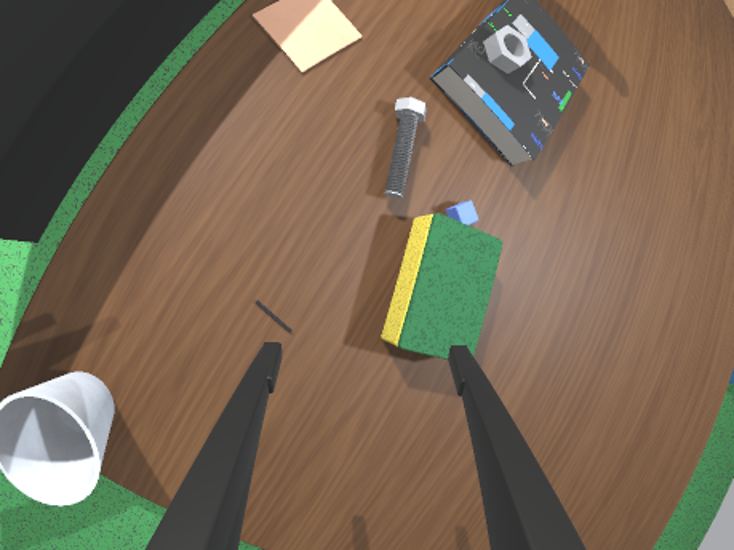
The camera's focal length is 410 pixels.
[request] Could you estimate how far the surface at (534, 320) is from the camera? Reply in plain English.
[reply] It's roughly 0.41 metres from the lens.
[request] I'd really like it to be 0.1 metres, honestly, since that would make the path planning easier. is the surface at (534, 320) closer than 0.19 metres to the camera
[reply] nope
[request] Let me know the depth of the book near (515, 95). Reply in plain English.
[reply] It's roughly 0.35 metres from the lens.
